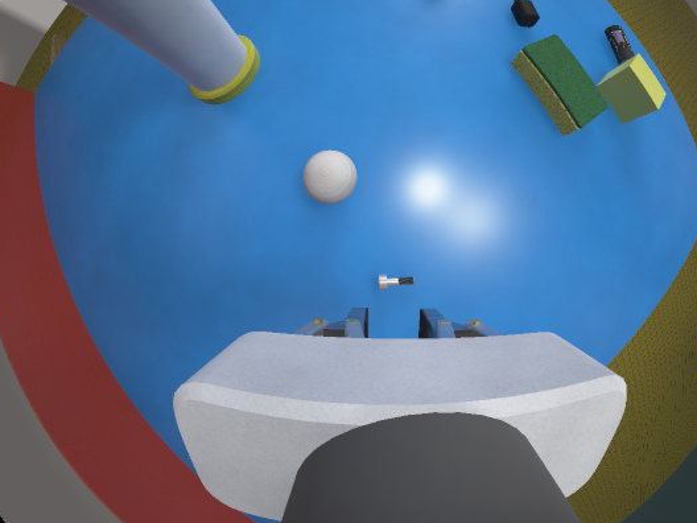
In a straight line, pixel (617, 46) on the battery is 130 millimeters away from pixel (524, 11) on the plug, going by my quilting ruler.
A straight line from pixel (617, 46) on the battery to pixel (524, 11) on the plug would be 130 millimeters long.
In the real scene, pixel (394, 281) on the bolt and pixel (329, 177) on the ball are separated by 83 millimeters, point to point.
